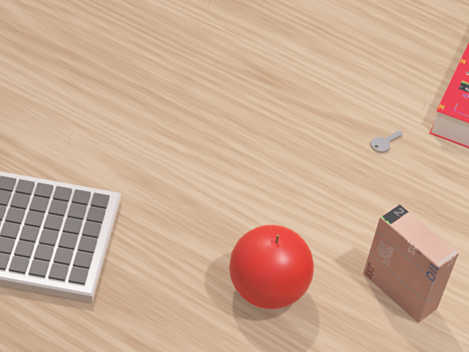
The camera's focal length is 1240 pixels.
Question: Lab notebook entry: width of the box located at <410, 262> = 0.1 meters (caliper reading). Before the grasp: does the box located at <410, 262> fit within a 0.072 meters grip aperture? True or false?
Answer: false

